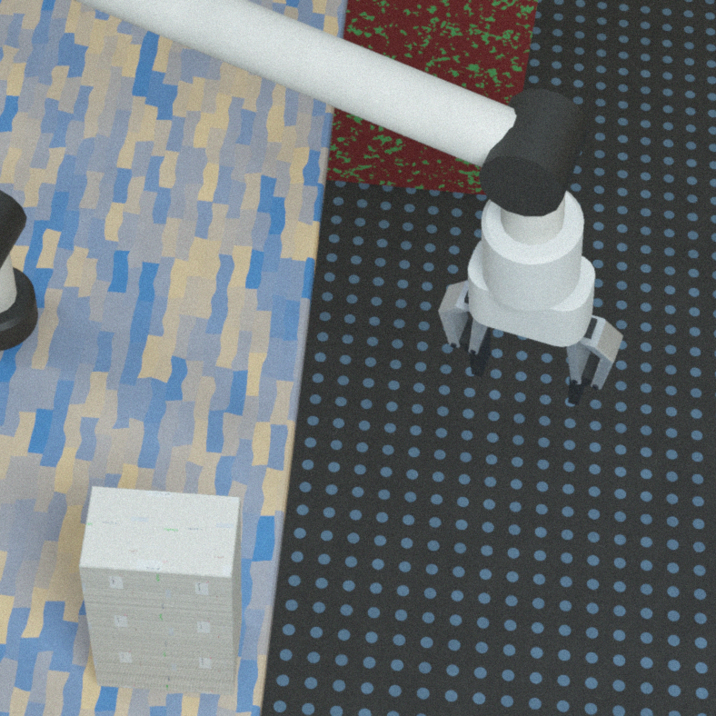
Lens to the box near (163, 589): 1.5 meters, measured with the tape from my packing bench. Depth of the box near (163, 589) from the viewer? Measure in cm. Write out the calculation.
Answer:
Depth = 150.0 cm (your figure)
No estimate is needed, so the answer is 150.0 cm.
